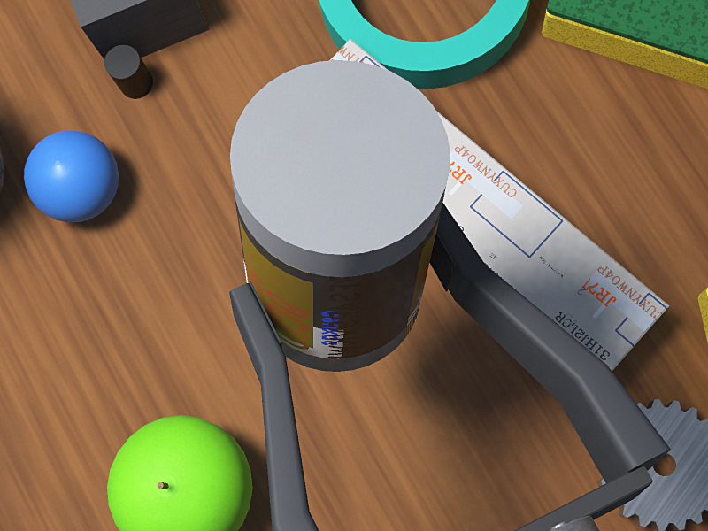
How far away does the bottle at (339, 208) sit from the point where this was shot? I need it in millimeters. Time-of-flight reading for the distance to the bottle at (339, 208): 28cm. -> 280 millimetres
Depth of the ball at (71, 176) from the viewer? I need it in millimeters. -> 475 millimetres
